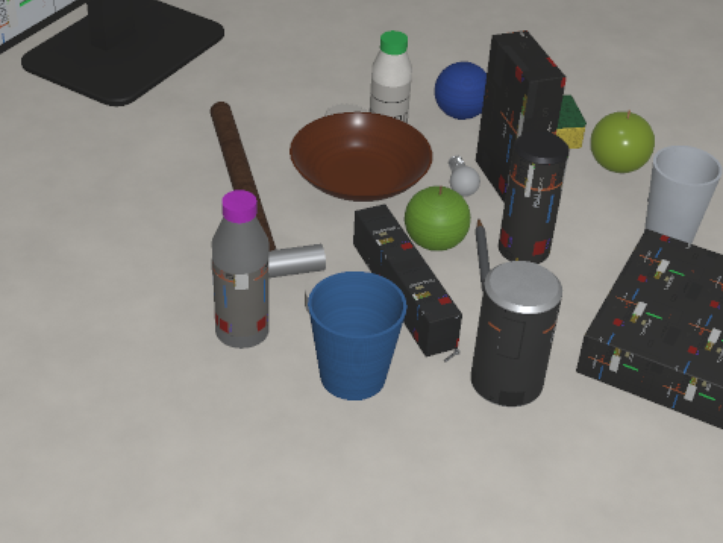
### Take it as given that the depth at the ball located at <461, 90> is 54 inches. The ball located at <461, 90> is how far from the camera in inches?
54 inches

